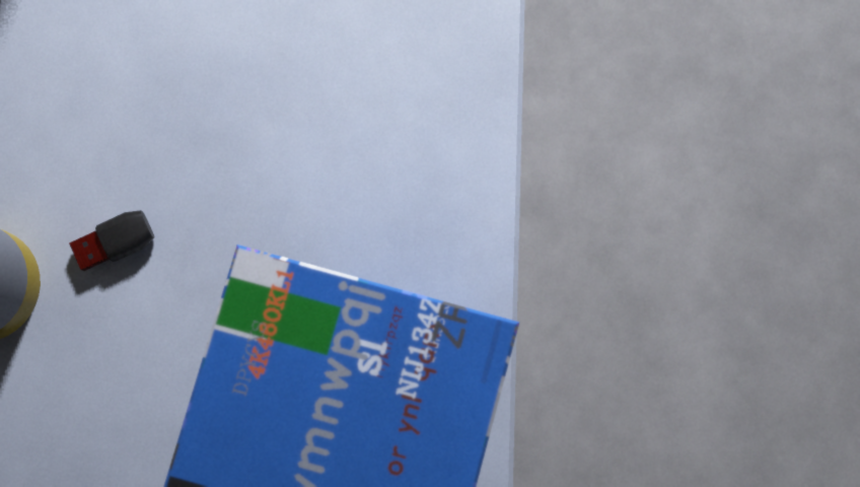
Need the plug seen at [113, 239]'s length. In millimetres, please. About 32 mm.
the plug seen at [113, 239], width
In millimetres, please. About 16 mm.
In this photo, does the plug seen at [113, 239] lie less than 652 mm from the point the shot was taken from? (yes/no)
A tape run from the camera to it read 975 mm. No.
